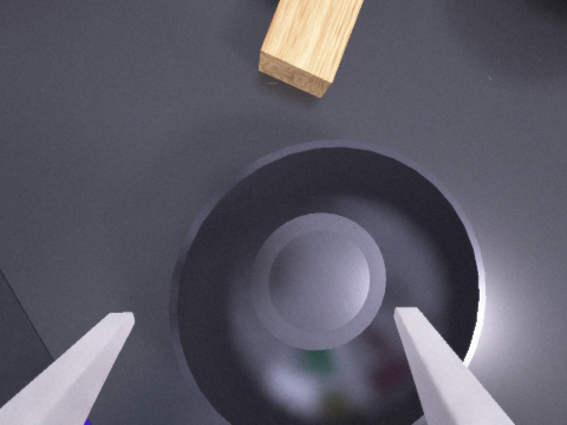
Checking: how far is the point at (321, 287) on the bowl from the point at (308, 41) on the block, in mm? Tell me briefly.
roughly 116 mm
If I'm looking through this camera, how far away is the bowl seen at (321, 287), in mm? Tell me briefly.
Roughly 177 mm from the viewpoint.
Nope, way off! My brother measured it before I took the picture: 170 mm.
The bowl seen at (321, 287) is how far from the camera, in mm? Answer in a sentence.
It's 170 mm, as stated.
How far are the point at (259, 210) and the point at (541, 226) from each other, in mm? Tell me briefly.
Straight line: 158 mm.
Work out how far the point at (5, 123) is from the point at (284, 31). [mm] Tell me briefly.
124 mm
